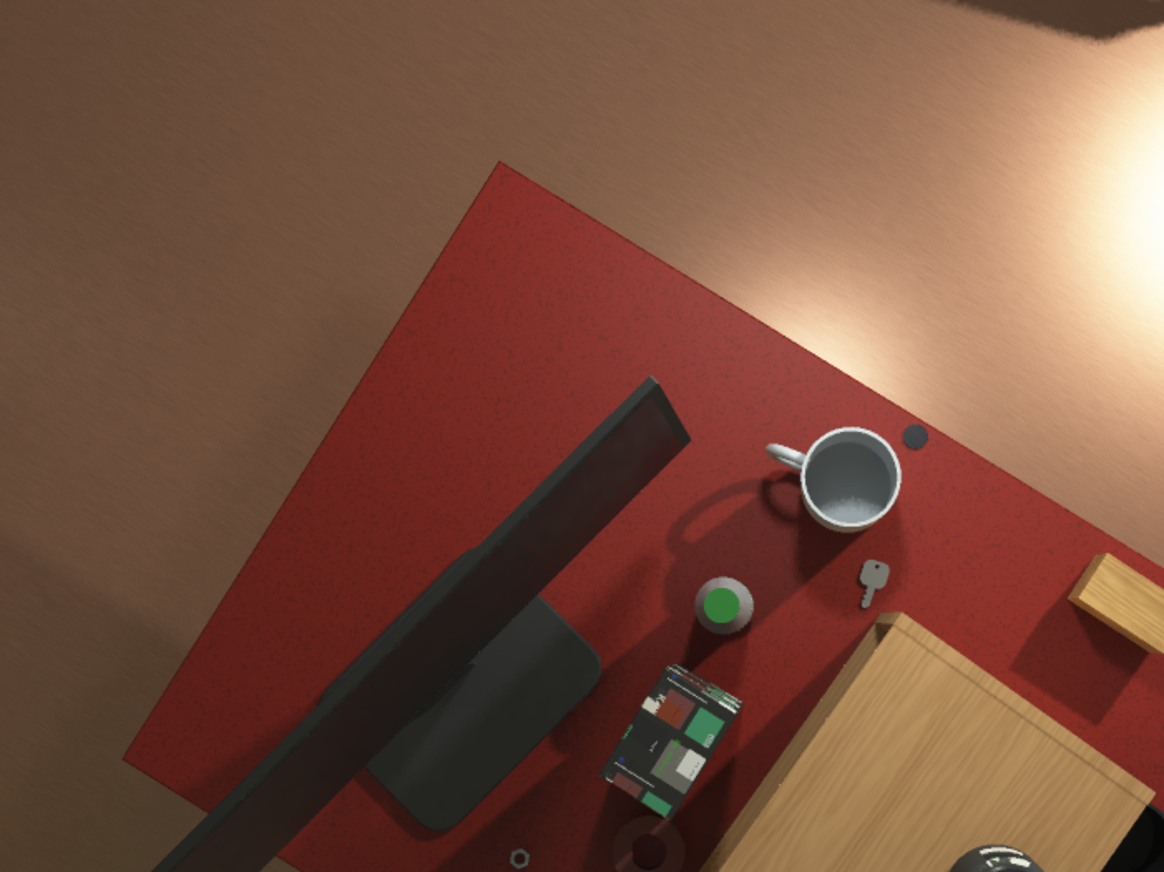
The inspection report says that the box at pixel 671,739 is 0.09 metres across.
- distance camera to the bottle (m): 2.04
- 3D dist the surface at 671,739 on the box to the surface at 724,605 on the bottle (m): 0.17
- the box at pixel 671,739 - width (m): 0.09
